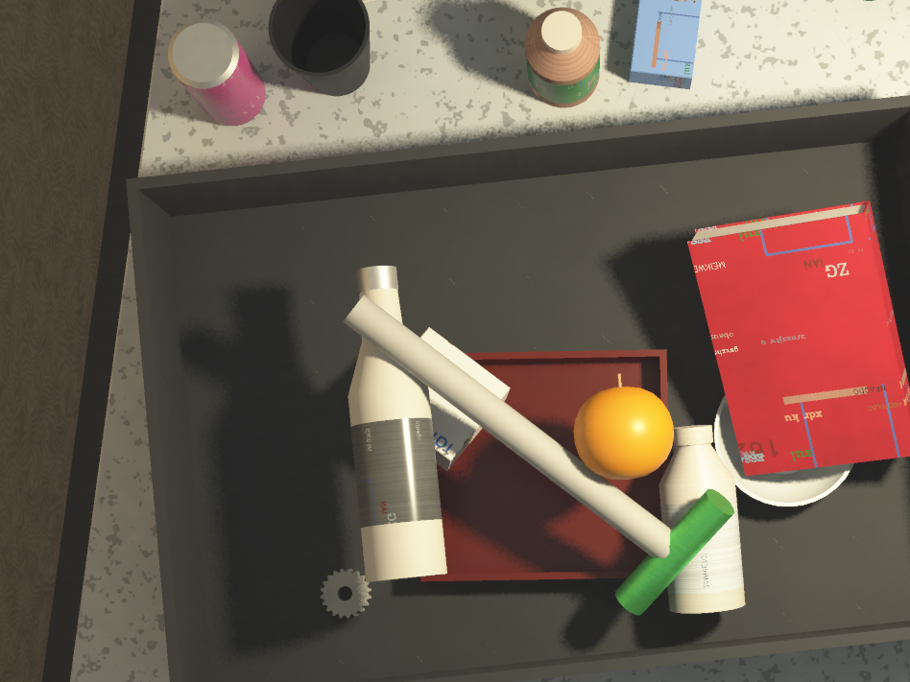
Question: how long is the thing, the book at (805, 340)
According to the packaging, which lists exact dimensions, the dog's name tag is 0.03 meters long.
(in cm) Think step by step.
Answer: Depth ≈ 151.7 cm
Endpoints: (777, 216), (830, 466)
Size in the image = √((830 − 777)² + (466 − 216)²) = 256 px
Focal length ≈ 2030 px
True size = depth × size in the image / focal length = 151.7 × 256 / 2030 = 19.1 cm
